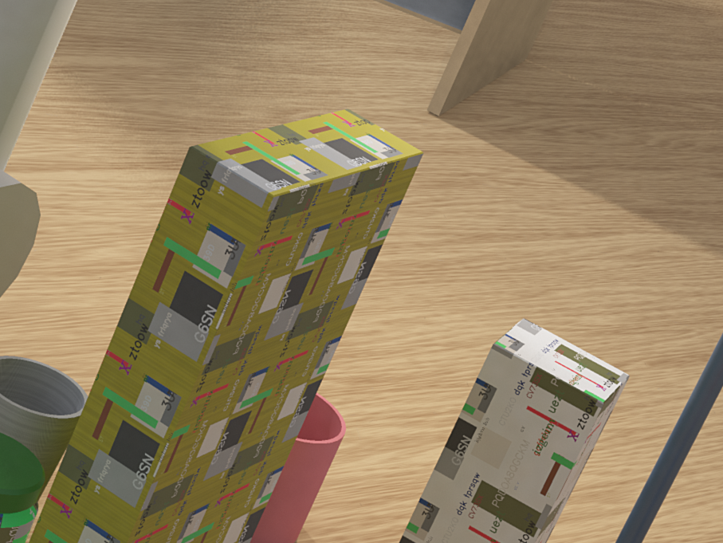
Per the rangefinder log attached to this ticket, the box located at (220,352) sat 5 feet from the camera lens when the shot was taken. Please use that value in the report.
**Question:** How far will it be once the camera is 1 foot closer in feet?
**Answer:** It works out to 4 feet.

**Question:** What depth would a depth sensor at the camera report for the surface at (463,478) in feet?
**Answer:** The depth is 6 feet.

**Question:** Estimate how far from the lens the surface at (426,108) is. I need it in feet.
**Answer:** The camera is 10 feet from the surface at (426,108).

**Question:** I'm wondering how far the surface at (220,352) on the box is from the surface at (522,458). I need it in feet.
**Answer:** I get 1 foot.

